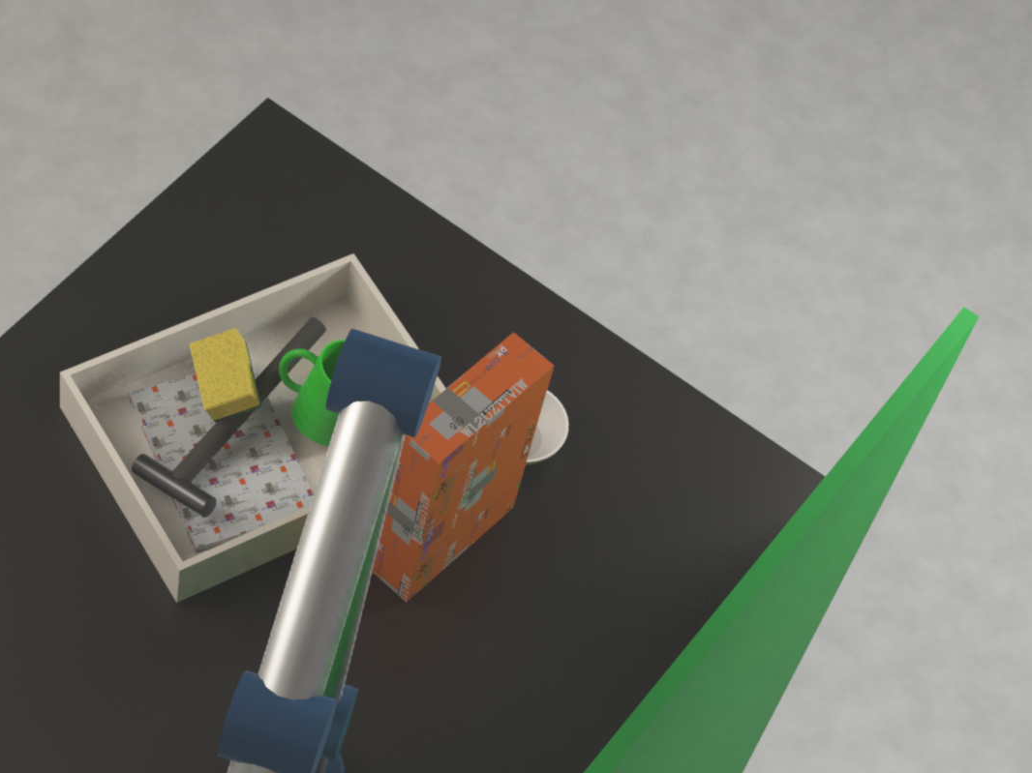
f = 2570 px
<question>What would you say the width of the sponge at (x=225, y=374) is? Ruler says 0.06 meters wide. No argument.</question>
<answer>0.06 meters</answer>
